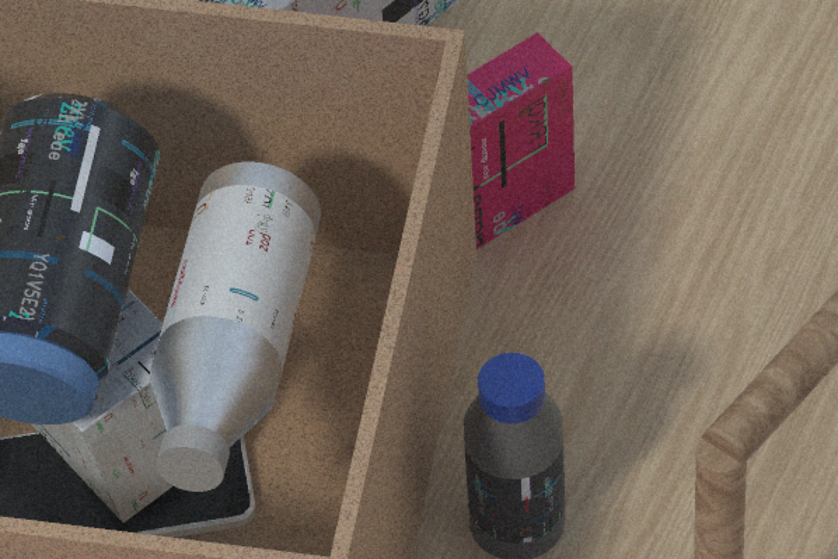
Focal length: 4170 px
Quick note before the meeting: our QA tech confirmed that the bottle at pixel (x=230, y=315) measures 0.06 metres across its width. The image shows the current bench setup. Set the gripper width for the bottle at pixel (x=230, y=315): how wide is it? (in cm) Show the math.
Actual size = 6.0 cm, as given
There's nothing to calculate: the width is 6.0 cm.
